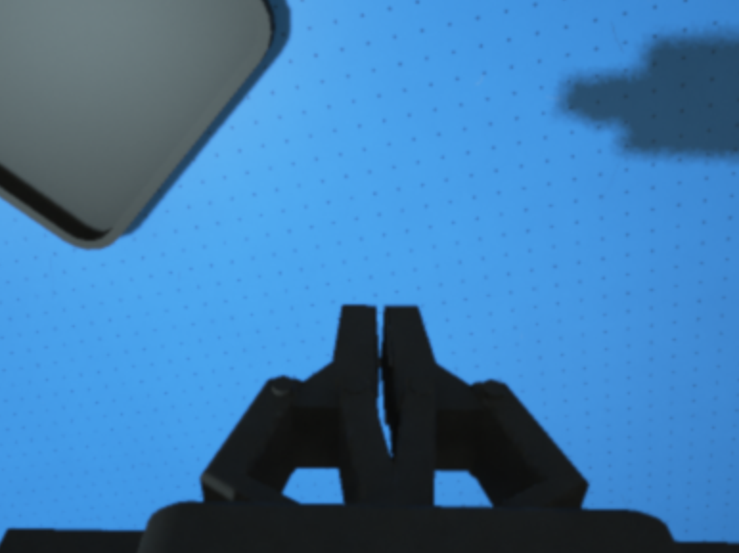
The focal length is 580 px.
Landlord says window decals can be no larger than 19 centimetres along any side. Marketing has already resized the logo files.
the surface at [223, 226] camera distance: 35 centimetres.
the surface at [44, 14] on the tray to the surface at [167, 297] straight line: 18 centimetres.
